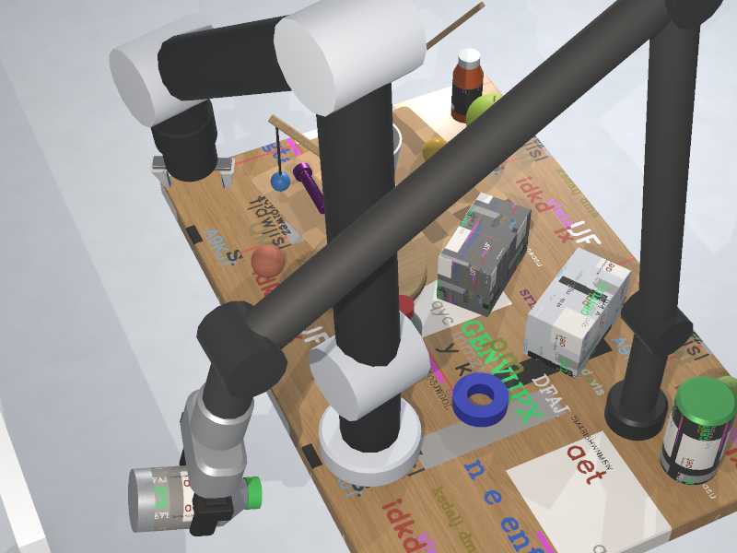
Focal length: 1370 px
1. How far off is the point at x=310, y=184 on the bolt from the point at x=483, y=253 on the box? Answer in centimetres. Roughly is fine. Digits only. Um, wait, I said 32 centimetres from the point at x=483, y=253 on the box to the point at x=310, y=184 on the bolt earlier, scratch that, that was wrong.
29
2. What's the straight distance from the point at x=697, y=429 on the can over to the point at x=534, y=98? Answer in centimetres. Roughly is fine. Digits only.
54
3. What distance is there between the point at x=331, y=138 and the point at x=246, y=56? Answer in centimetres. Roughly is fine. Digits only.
12
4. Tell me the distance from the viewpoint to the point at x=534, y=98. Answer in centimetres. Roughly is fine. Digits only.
108
